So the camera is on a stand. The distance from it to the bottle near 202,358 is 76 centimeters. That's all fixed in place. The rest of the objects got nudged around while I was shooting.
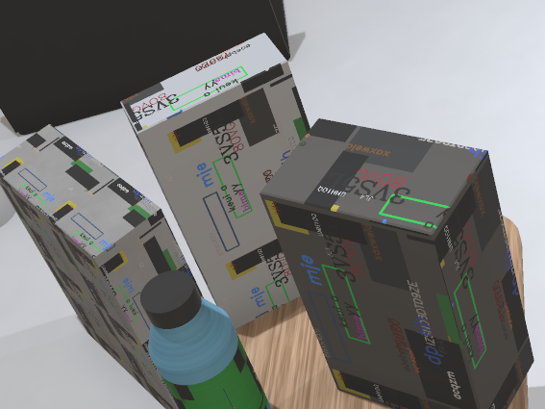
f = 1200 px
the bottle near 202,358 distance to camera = 76 centimeters
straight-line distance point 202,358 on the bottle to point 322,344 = 9 centimeters
